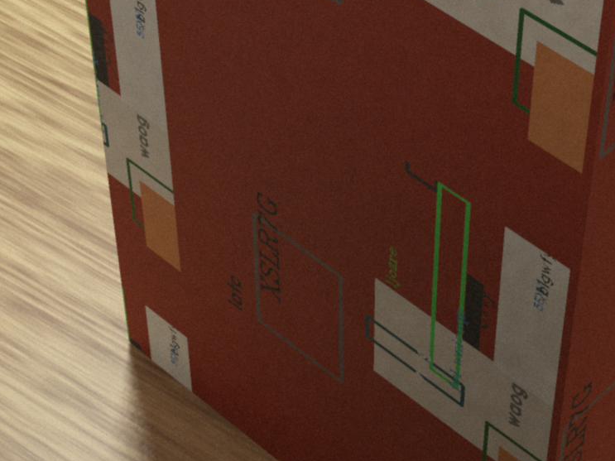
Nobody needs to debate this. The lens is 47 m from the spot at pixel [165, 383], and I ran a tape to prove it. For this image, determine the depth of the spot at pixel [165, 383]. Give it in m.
Roughly 0.691 m. The 47 m figure must have the wrong number or unit.
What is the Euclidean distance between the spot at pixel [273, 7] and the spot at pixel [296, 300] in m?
0.113 m
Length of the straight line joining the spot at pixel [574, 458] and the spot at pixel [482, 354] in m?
0.043 m
